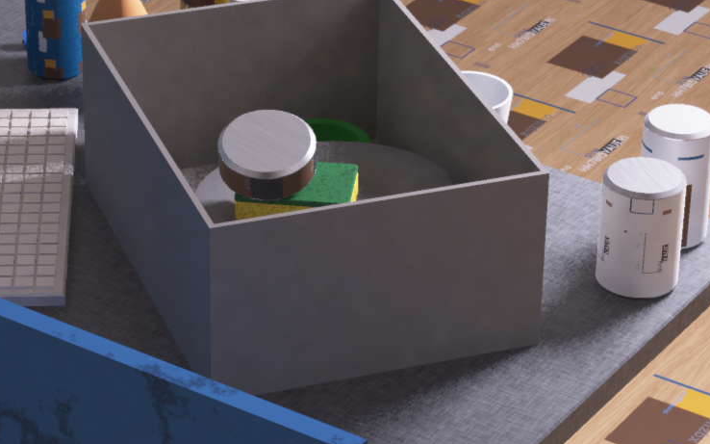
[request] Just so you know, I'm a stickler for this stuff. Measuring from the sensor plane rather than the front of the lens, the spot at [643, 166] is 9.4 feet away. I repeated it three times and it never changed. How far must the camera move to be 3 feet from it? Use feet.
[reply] 6.4
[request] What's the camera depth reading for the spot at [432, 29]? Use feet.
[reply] 18.1
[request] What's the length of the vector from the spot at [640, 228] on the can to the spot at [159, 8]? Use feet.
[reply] 9.4
